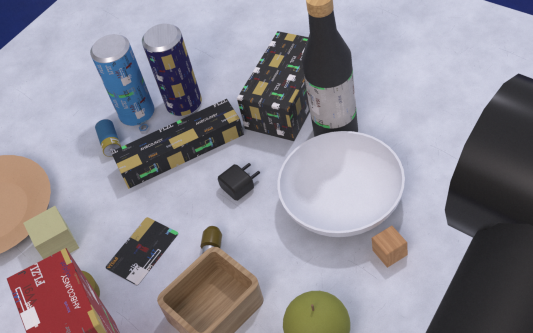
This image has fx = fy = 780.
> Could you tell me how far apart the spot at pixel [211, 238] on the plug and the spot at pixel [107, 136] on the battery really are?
24 cm
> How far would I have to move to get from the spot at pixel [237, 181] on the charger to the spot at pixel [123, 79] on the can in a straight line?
21 cm
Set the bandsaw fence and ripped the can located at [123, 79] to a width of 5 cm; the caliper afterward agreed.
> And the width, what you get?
5 cm
